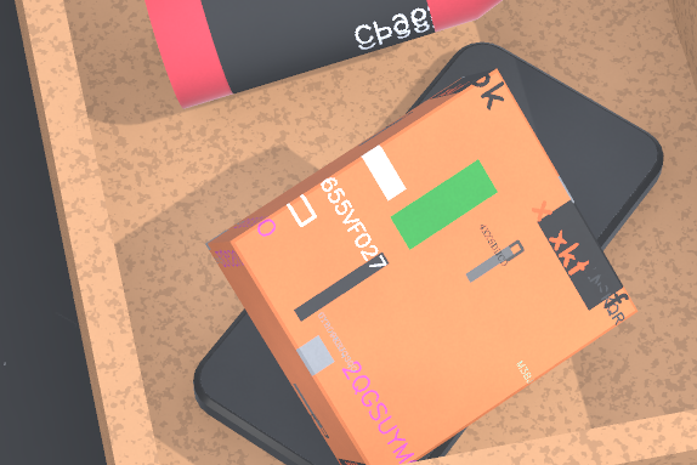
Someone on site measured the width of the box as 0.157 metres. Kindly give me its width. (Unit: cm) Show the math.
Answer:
Real size = 15.7 cm (your figure)
Answer: 15.7 cm
